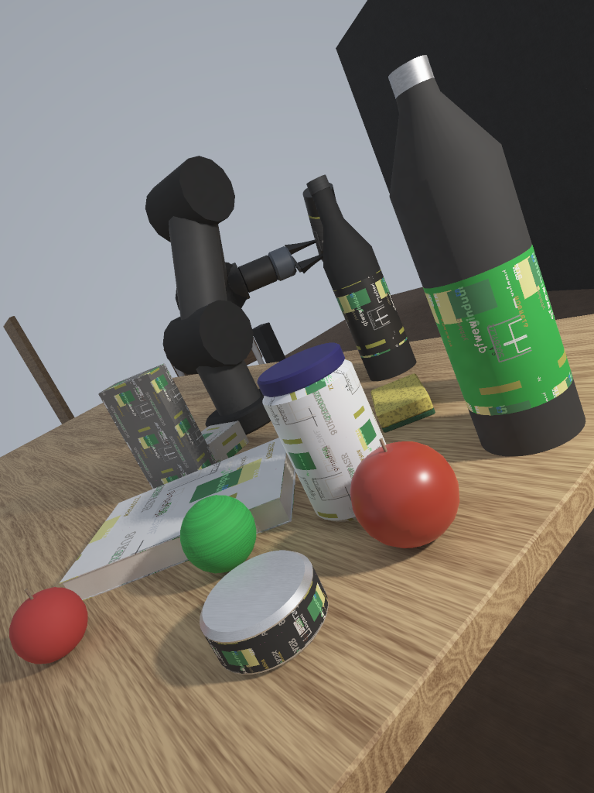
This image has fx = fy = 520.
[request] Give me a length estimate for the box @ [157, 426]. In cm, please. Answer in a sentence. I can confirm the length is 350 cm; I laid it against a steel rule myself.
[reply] I think there's been a mix-up: it looks like 14.5 cm, not 350 cm.
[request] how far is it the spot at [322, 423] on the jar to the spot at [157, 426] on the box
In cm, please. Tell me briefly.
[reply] approx 31.6 cm
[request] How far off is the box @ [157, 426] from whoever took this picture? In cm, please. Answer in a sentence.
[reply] Its depth is about 66.2 cm.
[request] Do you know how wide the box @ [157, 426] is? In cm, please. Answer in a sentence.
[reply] It's about 9.6 cm across.
